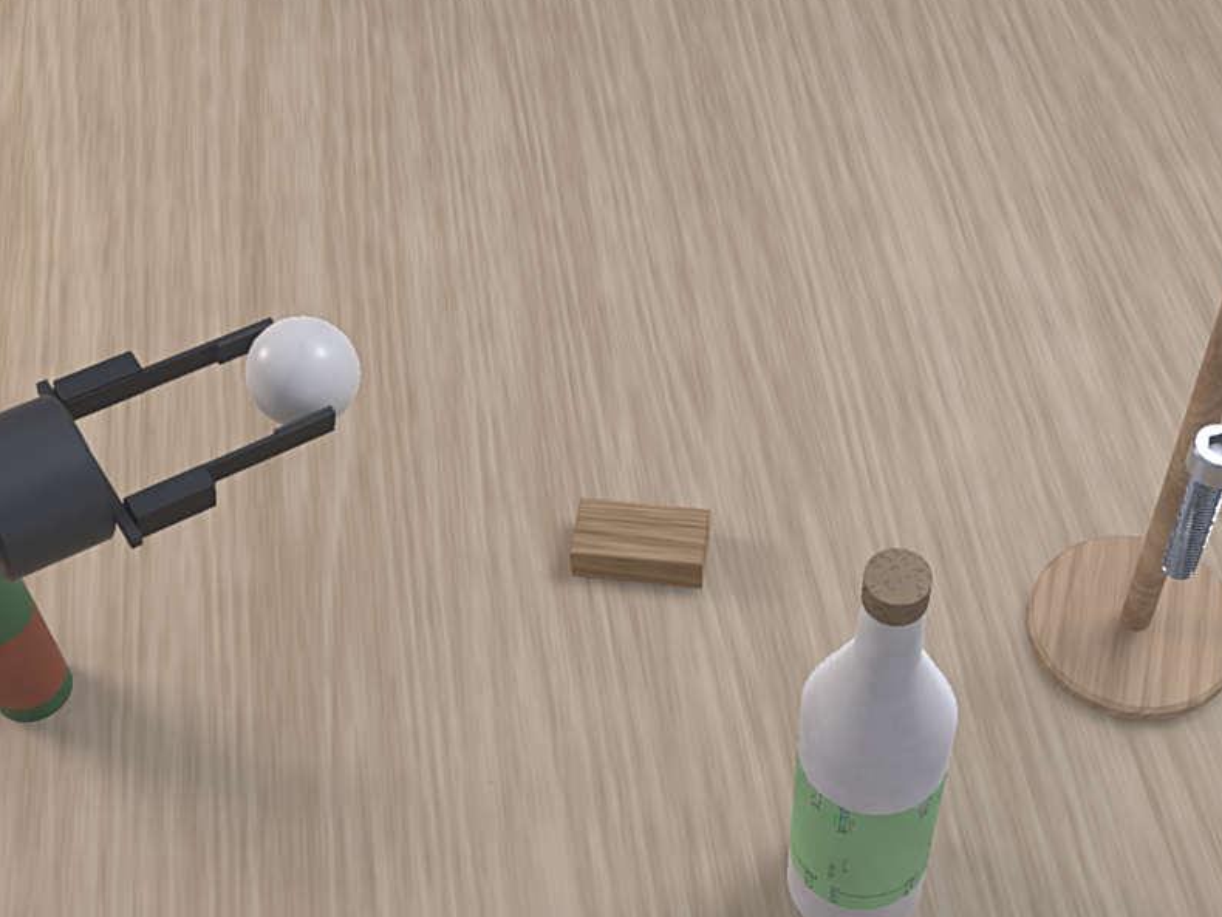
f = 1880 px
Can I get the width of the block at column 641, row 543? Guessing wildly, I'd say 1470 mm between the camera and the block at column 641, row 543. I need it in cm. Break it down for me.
Distance: about 117.4 cm
Endpoints: (636, 580), (643, 503)
Size in the image = sqrt((643 - 636)^2 + (580 - 503)^2) = 77 px
Actual size = distance * size in the image / focal length = 117.4 * 77 / 1880 = 4.8 cm
